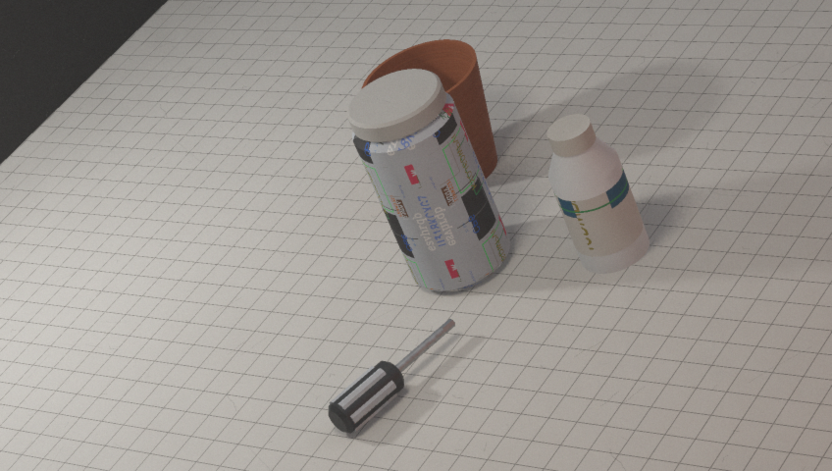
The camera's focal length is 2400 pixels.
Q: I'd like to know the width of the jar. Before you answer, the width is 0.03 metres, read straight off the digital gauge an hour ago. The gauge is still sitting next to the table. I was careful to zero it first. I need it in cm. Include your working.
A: Physical size = 3.0 cm (as stated)
So the width is 3.0 cm.
